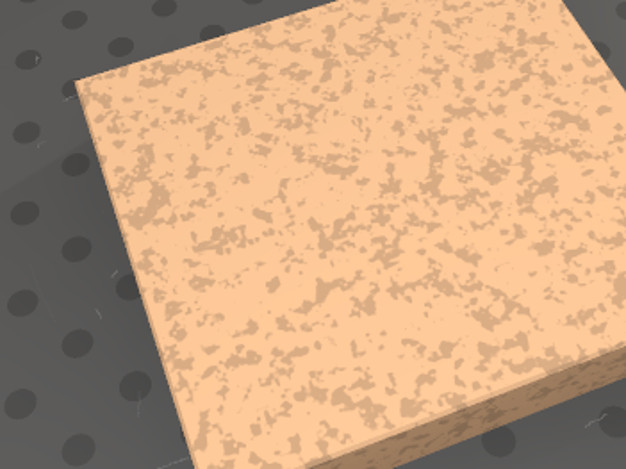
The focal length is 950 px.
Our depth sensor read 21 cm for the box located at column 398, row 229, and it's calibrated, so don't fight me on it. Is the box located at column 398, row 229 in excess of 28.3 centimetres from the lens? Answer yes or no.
no
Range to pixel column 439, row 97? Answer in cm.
22.9 centimetres
